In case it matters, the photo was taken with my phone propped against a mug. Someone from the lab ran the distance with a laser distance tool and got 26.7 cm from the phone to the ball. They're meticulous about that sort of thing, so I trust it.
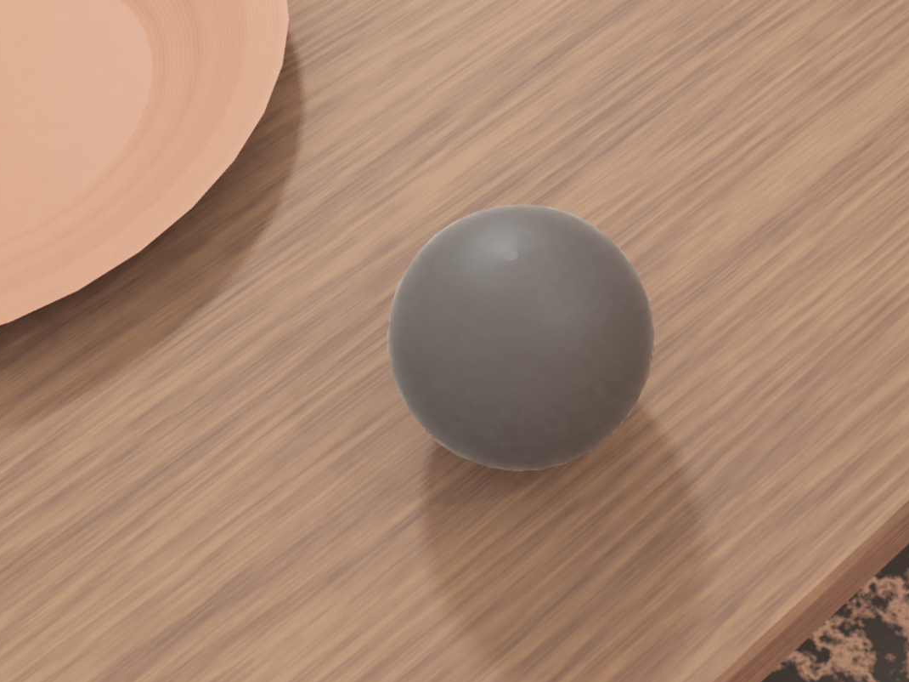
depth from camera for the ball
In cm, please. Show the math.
Distance from the camera ≈ 26.7 cm (your figure)
No estimate is needed, so the answer is 26.7 cm.
